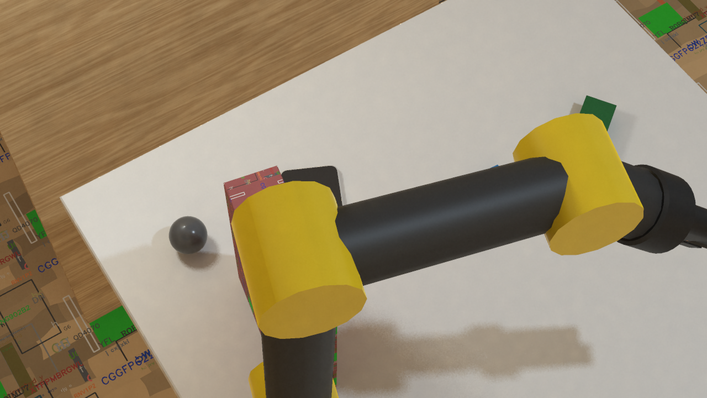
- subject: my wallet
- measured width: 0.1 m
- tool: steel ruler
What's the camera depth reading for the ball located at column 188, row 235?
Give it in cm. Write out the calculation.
Real size: about 4.4 cm
Opposite edges: (168, 235), (207, 235)
Apparent size = 207 - 168 = 39 px
Focal length: about 1120 px
Depth = focal length * real size / apparent size = 1120 * 4.4 / 39 = 126.4 cm
